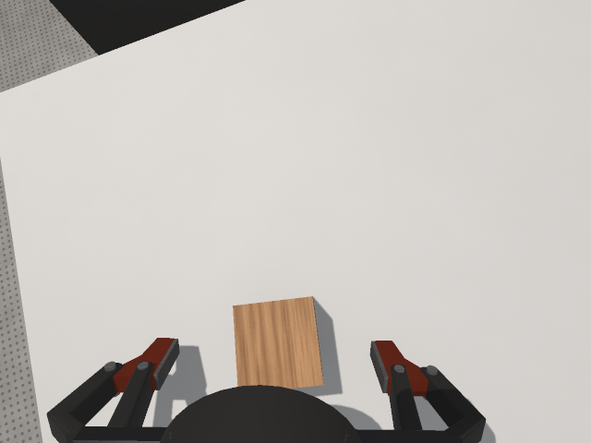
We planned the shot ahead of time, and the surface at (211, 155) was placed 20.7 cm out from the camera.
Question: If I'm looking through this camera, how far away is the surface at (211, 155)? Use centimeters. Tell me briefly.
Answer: Measured from the camera, the surface at (211, 155) is 20.7 cm away.

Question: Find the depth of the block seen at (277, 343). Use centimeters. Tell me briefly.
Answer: The range from the camera to the block seen at (277, 343) is 13.8 cm.

